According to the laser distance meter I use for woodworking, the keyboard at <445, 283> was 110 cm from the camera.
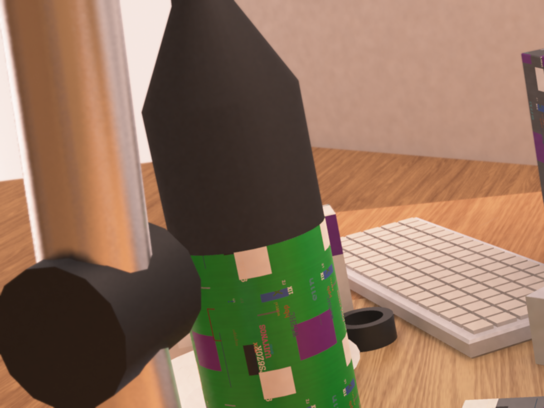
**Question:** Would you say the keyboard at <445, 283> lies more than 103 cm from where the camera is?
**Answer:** yes

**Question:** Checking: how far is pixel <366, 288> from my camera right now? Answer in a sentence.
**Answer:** The depth is 115 cm.

